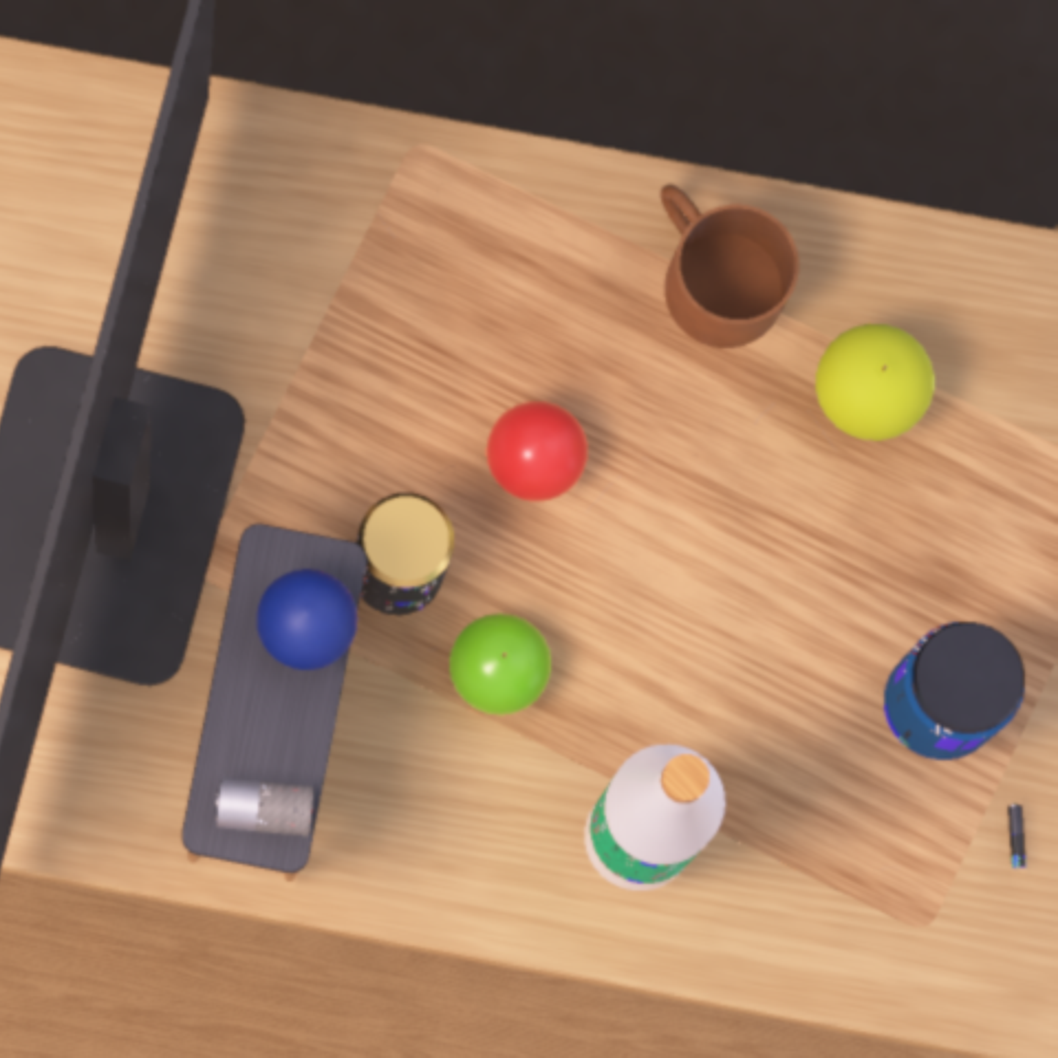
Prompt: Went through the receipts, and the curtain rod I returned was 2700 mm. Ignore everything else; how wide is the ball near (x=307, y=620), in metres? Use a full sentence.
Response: In reality, the ball near (x=307, y=620) is 0.06 meters wide.

